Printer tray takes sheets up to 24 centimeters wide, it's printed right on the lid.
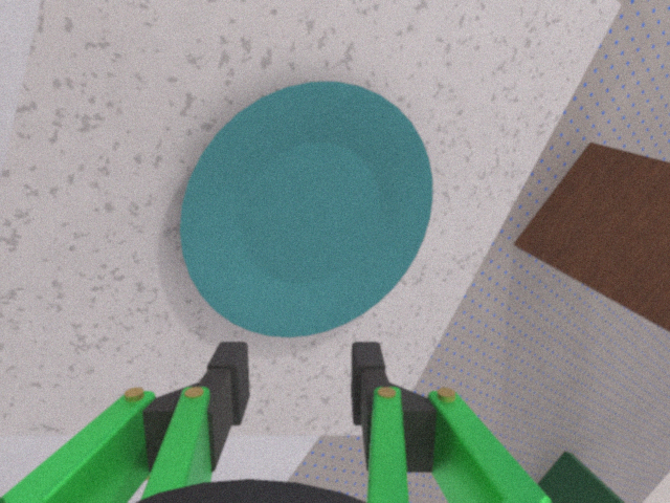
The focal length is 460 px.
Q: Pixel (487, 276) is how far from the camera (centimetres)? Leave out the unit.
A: 170.1
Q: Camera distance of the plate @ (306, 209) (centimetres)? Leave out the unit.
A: 37.8
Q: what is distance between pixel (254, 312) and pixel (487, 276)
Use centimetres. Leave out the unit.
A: 146.1
